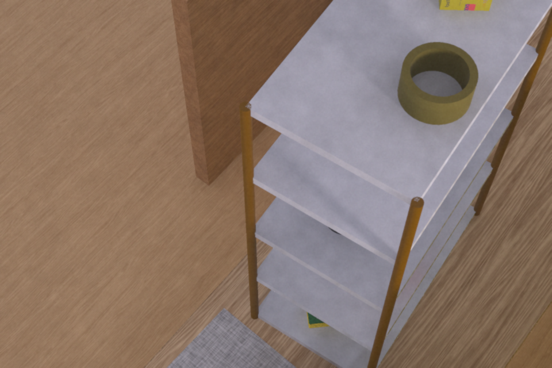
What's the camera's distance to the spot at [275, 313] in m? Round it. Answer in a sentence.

Measured from the camera, the spot at [275, 313] is 1.8 m away.

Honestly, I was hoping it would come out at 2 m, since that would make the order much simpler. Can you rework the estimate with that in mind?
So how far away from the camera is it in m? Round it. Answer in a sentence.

The spot at [275, 313] has a depth from the camera of 1.8 m.

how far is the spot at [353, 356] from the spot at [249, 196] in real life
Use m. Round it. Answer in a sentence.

In the real scene, the spot at [249, 196] and the spot at [353, 356] are separated by 0.5 m, point to point.

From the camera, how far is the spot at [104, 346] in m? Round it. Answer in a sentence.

The distance from the camera to the spot at [104, 346] is 2.8 m.

